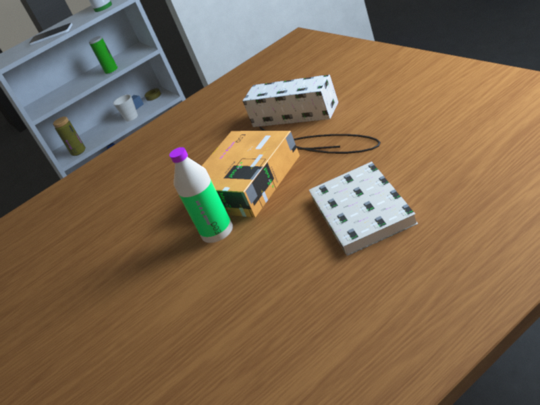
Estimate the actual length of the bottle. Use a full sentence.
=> Along its longest axis, the bottle measures 7.9 inches.
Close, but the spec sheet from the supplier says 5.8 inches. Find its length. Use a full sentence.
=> The span of the bottle along its longest direction is 5.8 inches.
